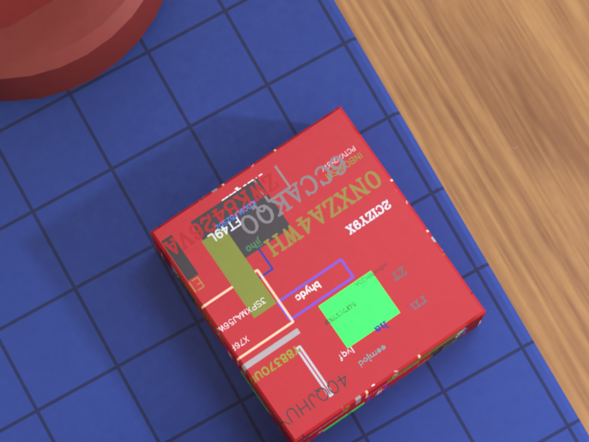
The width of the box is 7.4cm.
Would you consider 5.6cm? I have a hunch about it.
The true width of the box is 7.4cm.
